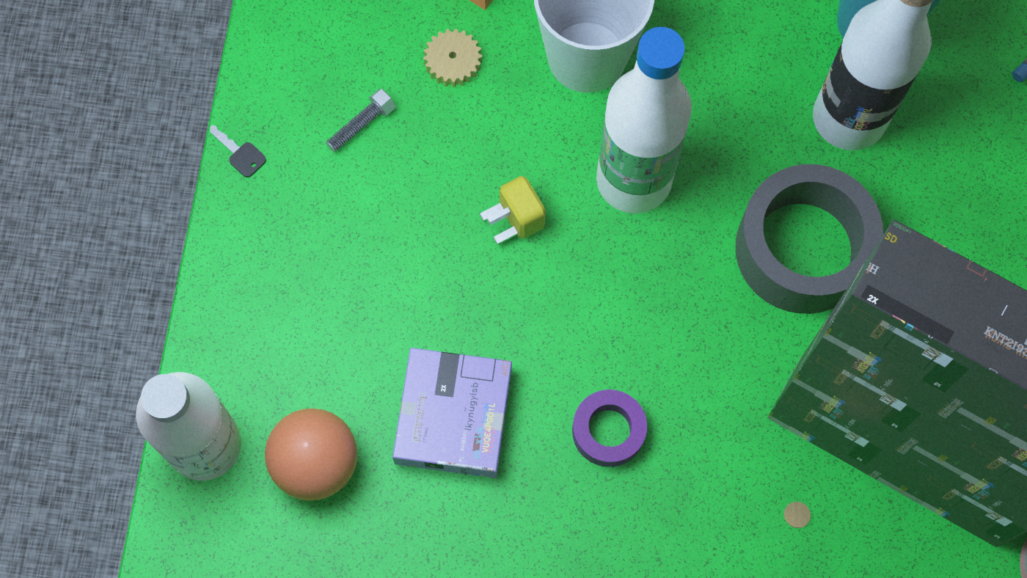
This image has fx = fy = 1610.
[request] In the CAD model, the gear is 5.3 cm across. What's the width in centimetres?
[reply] 5.3
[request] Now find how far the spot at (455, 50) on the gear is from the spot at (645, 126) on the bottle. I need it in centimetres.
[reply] 27.4
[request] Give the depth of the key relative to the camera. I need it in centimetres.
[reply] 147
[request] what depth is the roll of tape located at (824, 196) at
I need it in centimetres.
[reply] 143.4
